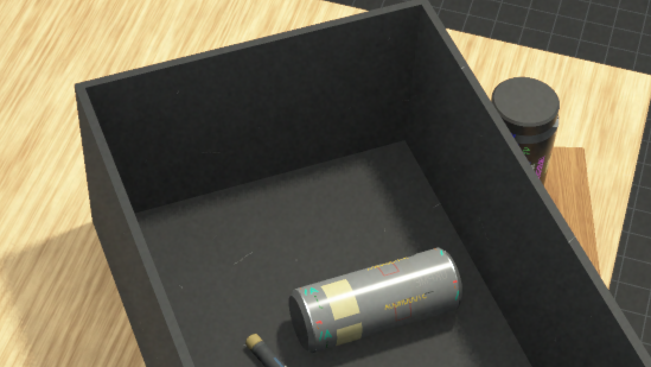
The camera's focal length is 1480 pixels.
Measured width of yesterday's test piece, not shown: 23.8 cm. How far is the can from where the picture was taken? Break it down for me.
Actual size ≈ 5.2 cm
Edges: (366, 268), (385, 331)
Size in pixels = √((385 - 366)² + (331 - 268)²) = 66 px
Distance from the camera = focal length · actual size / size in pixels = 1480 · 5.2 / 66 = 116.6 cm
